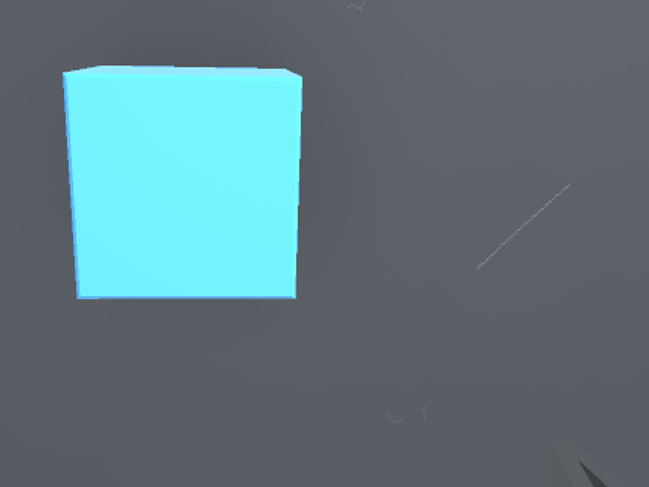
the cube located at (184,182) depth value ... 16 cm.
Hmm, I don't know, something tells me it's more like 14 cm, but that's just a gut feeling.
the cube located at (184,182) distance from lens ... 16 cm.
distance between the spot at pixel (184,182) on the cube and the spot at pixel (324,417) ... 11.3 cm.
